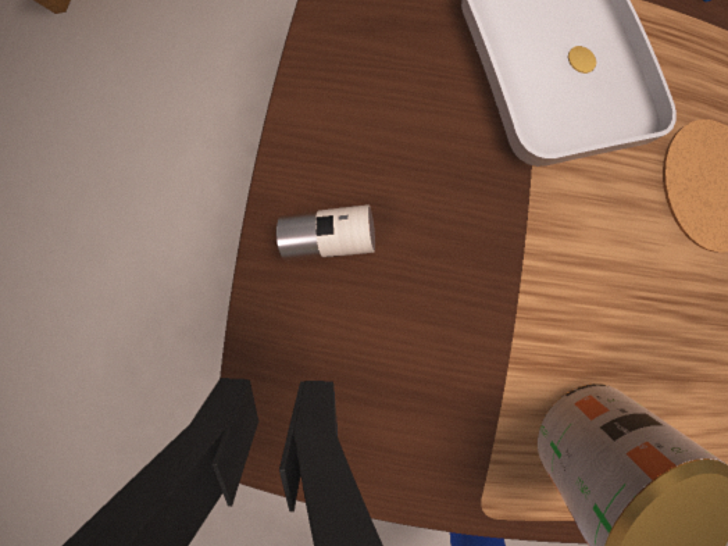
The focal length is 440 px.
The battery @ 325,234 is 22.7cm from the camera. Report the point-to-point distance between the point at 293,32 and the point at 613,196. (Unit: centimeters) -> 22.5cm
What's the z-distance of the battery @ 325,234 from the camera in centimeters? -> 22.7cm
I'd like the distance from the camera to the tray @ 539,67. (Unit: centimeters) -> 23cm
